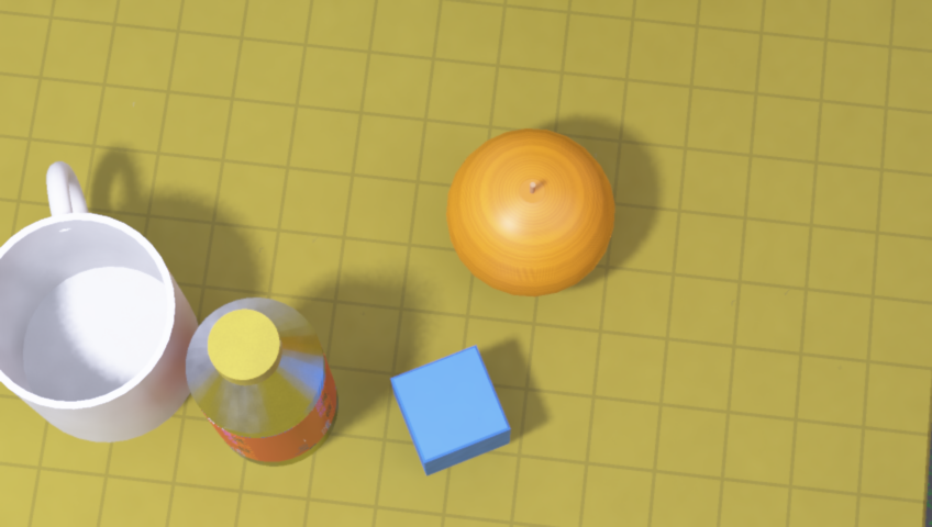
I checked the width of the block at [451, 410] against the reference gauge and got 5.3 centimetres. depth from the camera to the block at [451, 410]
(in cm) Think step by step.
True size: about 5.3 cm (from the question)
Edges: (408, 427), (495, 392)
Size in the image = sqrt((495 - 408)^2 + (427 - 392)^2) = 94 px
Focal length: about 2060 px
Distance from the camera = focal length * true size / size in the image = 2060 * 5.3 / 94 = 116.1 cm
